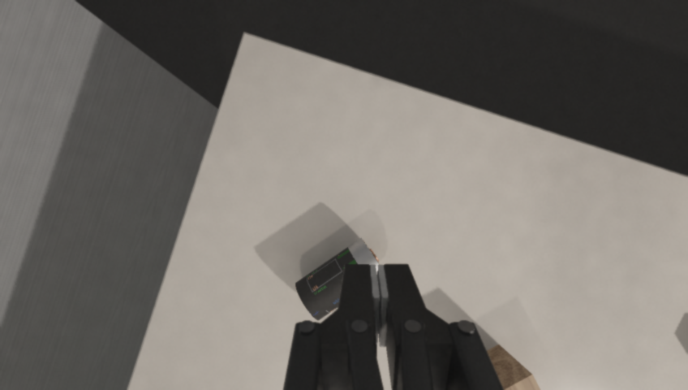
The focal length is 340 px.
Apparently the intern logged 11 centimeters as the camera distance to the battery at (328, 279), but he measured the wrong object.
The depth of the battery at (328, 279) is 24 centimeters.
